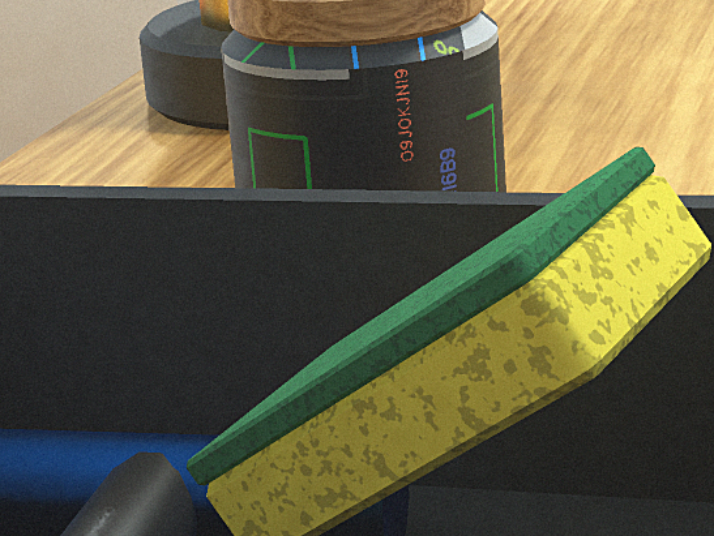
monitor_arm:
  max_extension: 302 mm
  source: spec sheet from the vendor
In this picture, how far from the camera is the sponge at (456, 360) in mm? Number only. 354
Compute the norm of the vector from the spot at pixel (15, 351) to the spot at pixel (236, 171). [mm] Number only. 102
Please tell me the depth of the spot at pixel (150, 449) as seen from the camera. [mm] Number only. 451
